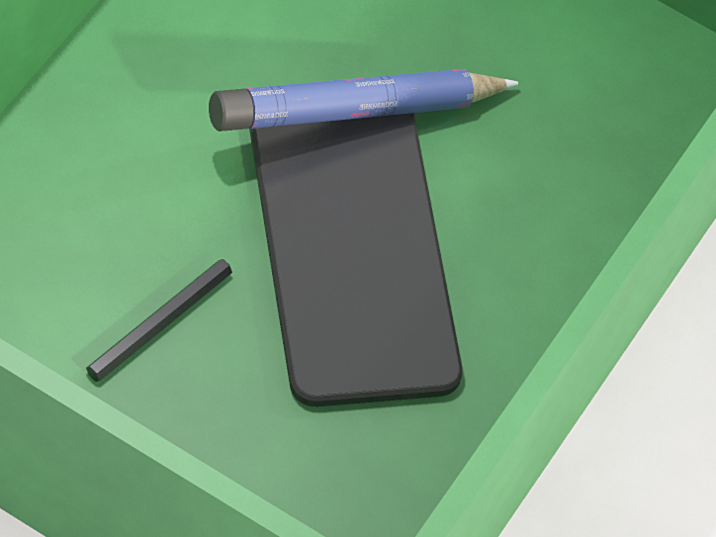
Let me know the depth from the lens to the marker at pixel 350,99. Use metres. 1.33
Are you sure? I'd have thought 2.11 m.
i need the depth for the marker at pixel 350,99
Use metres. 1.33
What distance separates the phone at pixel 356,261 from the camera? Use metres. 1.31
